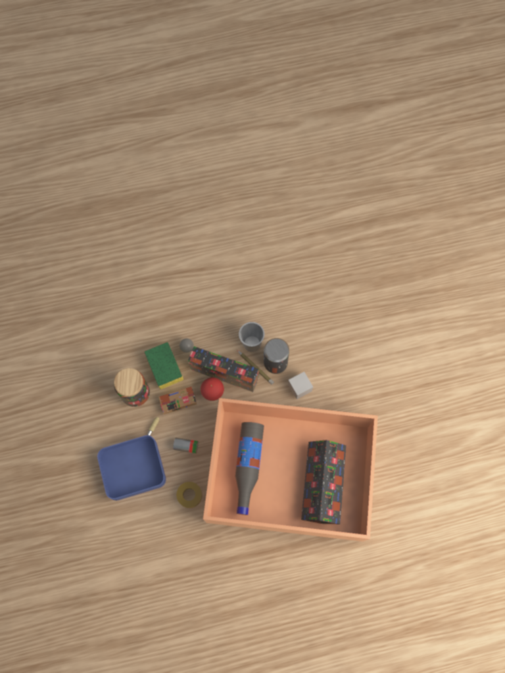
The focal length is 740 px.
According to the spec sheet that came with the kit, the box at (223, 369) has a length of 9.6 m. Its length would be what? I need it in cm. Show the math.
9.6 m can't be right, so I'll go by the picture.
Depth ≈ 192.6 cm
Opposite edges: (189, 356), (256, 380)
Size in pixels = √((256 - 189)² + (380 - 356)²) = 71 px
True size = depth × size in pixels / focal length = 192.6 × 71 / 740 = 18.5 cm
